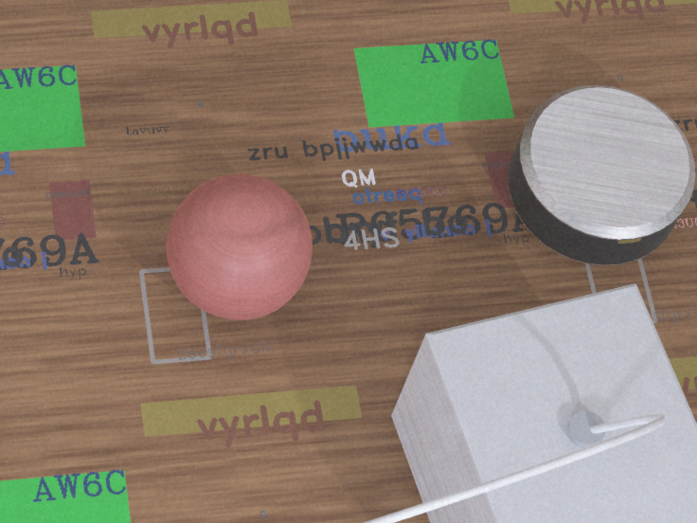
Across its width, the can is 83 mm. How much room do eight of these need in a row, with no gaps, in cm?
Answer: 66.4 cm
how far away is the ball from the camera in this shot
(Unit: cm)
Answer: Roughly 93.4 cm
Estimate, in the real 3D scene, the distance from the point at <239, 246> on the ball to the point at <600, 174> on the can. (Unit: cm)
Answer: Roughly 18.8 cm
